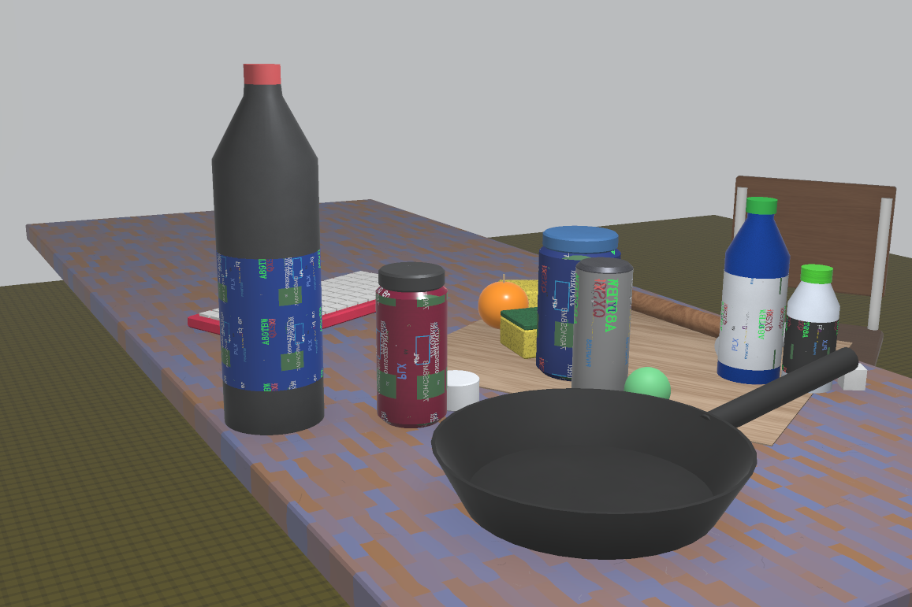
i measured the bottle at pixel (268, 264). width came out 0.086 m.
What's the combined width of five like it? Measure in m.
0.43 metres
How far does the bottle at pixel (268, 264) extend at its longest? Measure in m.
0.316 metres
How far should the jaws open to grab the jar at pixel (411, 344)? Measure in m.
0.062 metres
